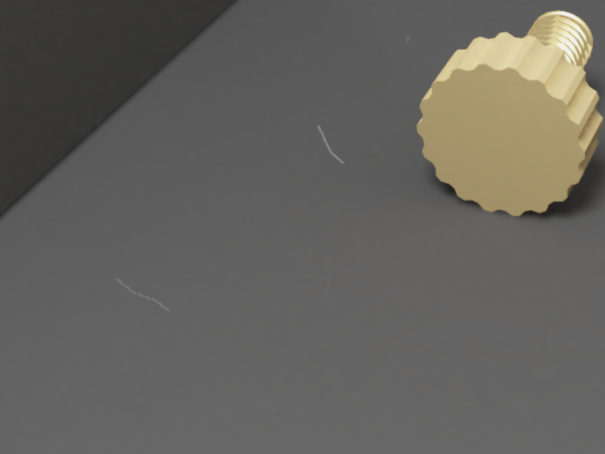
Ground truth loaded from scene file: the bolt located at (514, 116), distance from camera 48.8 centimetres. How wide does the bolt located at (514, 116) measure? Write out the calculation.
Distance from the camera ≈ 48.8 cm, as given
Endpoints: (417, 127), (595, 106)
Span in the image = √((595 - 417)² + (127 - 106)²) = 179 px
Focal length ≈ 1740 px
Actual span = distance from the camera · span in the image / focal length = 48.8 · 179 / 1740 = 5.0 cm
